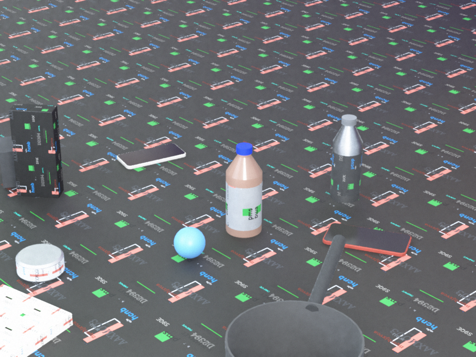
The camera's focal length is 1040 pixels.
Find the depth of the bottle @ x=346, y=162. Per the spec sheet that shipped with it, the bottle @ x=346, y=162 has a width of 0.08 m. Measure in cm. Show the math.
True size = 8.0 cm, as given
Edges: (332, 157), (362, 159)
Size in pixels = √((362 − 332)² + (159 − 157)²) = 30 px
Distance from the camera = focal length × true size / size in pixels = 1040 × 8.0 / 30 = 277.3 cm
